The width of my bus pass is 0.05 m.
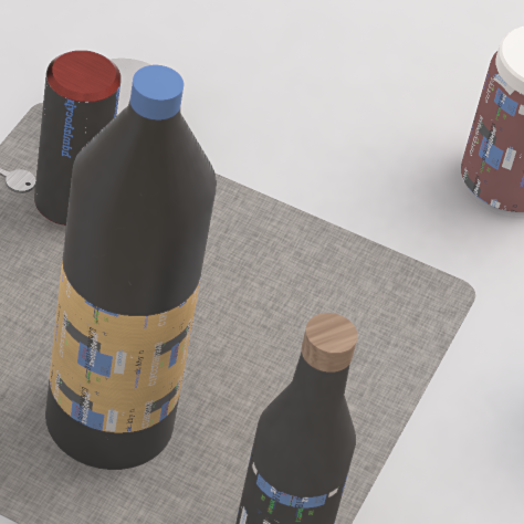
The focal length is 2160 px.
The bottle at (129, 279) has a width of 0.09 m.
